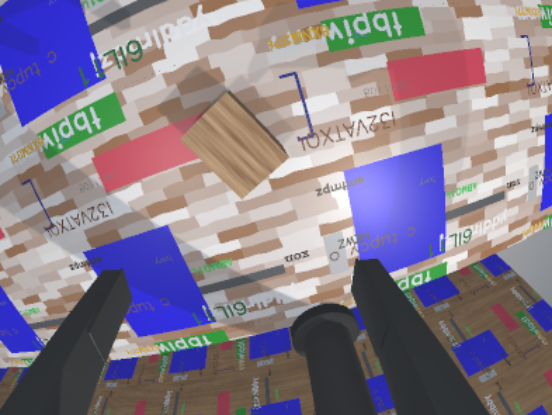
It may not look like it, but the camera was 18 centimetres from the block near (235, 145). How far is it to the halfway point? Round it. 9 centimetres
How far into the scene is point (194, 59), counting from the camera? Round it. 19 centimetres
